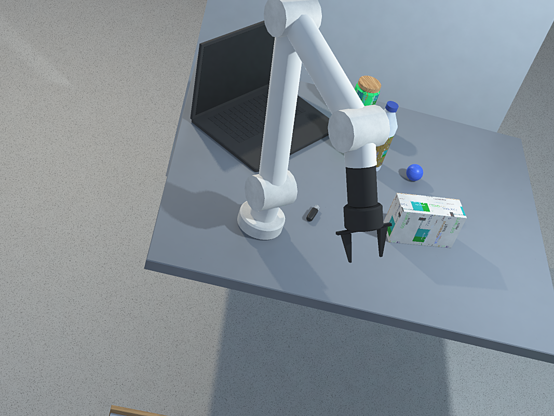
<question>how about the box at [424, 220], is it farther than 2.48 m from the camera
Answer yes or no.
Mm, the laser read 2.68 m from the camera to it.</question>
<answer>Yes.</answer>
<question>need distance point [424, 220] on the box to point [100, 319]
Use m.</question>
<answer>1.21 m.</answer>
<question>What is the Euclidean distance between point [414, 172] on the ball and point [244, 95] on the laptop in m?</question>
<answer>0.59 m.</answer>
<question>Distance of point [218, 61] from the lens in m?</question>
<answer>2.84 m.</answer>
